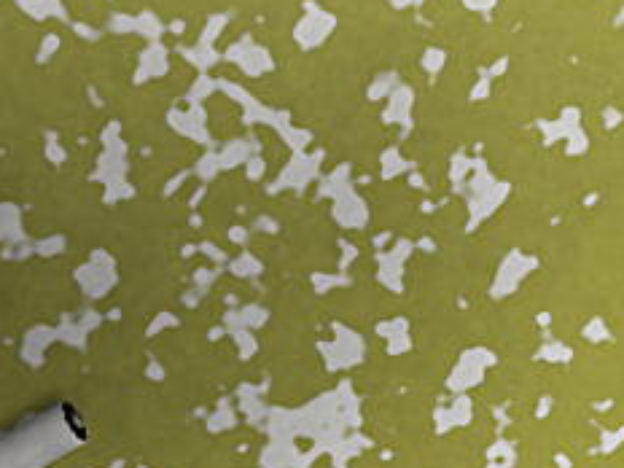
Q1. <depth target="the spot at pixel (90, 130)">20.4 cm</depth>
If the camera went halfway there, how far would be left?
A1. 10.2 cm

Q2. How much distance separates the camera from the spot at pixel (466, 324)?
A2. 22.9 cm

